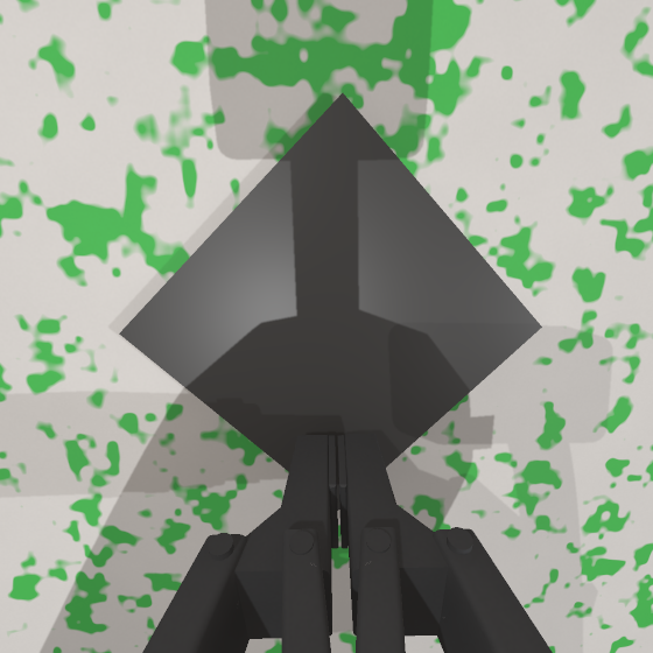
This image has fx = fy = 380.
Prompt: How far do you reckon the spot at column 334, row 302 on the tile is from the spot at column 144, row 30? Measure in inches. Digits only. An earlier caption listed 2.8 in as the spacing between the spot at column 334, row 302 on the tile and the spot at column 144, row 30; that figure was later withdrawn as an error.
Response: 3

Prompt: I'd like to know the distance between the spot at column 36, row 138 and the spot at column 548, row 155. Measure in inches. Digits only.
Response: 4.9

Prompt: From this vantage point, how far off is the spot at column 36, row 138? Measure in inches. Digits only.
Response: 3.5

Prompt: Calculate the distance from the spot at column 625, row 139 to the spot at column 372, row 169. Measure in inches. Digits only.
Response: 2.7

